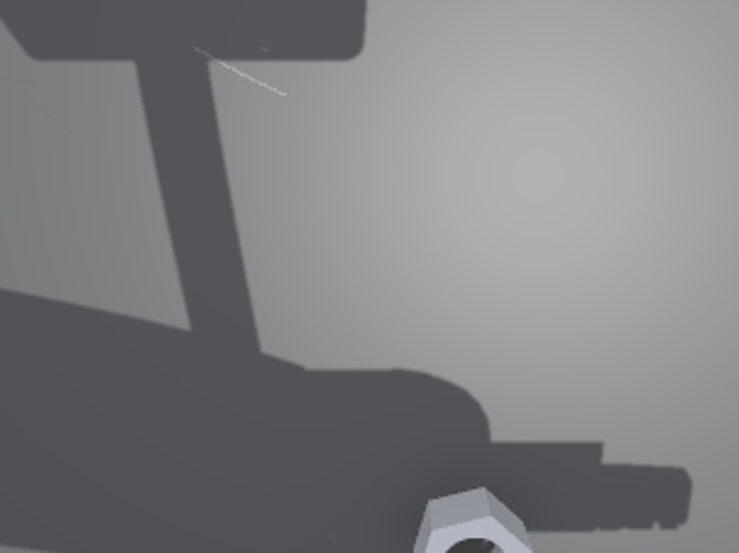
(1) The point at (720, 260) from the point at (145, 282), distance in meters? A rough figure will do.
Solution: Roughly 0.13 m.
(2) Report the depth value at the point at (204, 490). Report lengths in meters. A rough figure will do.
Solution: Roughly 0.18 m.
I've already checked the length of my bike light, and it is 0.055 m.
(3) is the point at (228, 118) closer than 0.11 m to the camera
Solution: Nope.
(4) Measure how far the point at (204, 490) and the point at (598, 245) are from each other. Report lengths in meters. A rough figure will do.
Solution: Roughly 0.12 m.
